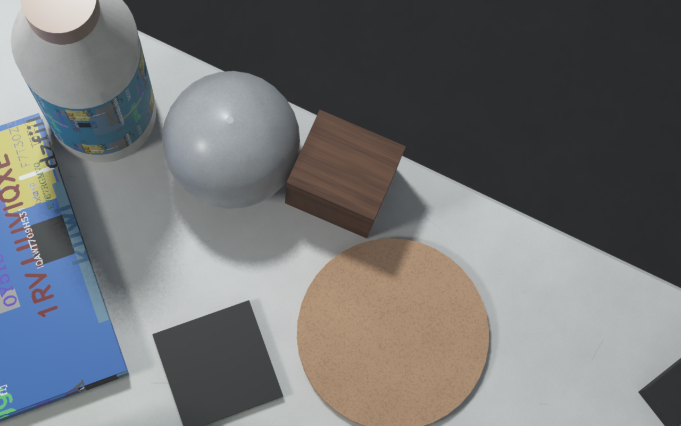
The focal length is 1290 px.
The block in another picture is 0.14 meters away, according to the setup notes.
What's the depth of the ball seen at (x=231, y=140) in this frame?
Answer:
0.59 meters
